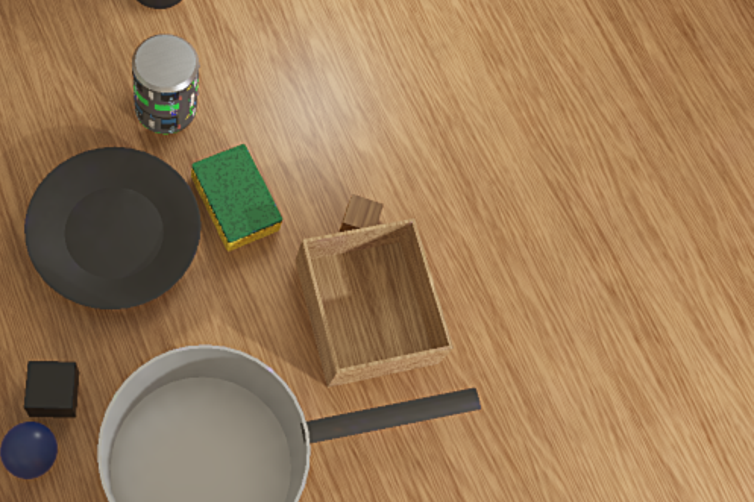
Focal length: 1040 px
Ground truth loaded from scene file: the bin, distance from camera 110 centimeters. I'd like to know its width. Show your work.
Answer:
Distance from the camera: about 110.0 cm (as stated)
Opposite edges: (309, 316), (434, 285)
Size in the image = sqrt((434 - 309)^2 + (316 - 285)^2) = 129 px
Physical size = distance from the camera * size in the image / focal length = 110.0 * 129 / 1040 = 13.6 cm
